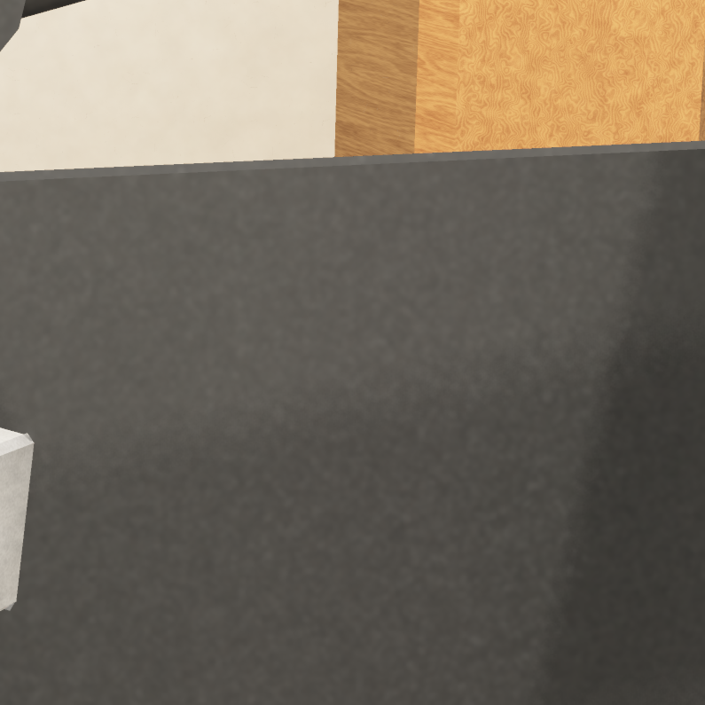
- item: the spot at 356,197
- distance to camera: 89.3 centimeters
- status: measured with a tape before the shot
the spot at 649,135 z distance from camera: 223.6 centimeters
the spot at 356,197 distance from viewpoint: 89.3 centimeters
